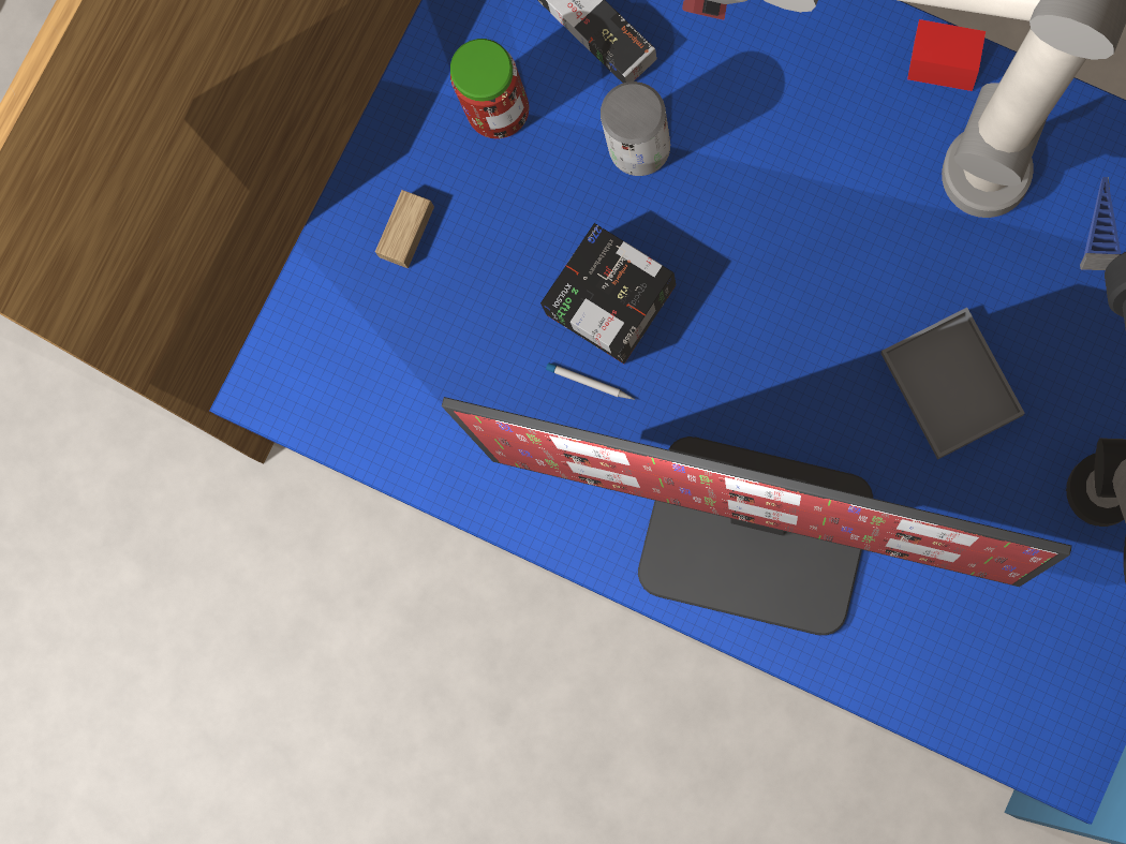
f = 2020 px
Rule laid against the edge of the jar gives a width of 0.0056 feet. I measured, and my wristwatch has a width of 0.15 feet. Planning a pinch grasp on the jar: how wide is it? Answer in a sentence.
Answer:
It looks closer to 0.2 feet, so I'd double-check that 0.0056 feet.
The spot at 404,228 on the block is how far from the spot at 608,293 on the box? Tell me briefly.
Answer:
Approximately 0.8 feet.
